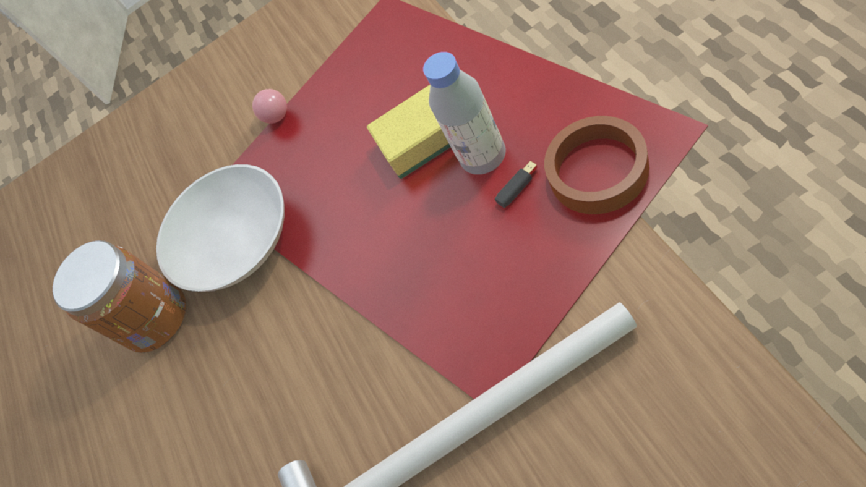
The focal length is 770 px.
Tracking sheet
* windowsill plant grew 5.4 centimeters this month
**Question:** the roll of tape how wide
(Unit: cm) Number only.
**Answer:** 9.4

